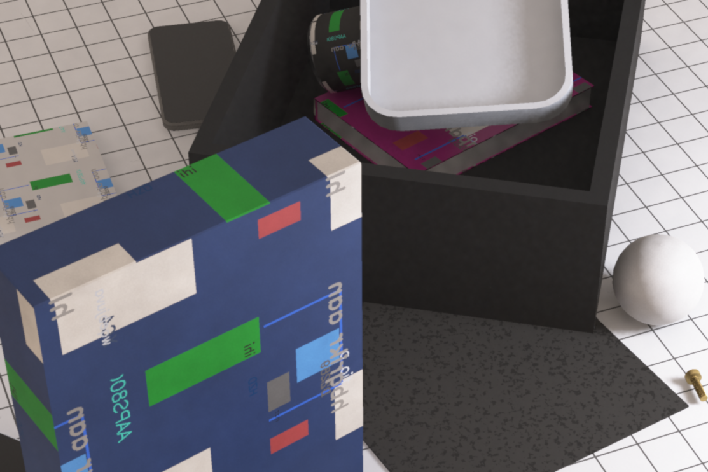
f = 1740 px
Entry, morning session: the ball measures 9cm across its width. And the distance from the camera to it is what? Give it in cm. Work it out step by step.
True size ≈ 9.0 cm (from the question)
Endpoints: (612, 279), (703, 279)
Size in the image = 703 - 612 = 91 px
Distance = focal length · true size / size in the image = 1740 · 9.0 / 91 = 172.1 cm
